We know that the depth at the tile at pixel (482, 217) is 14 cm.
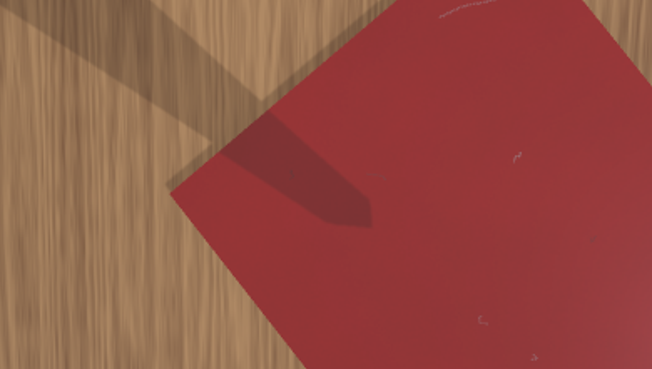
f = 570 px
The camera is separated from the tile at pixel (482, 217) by 14 cm.
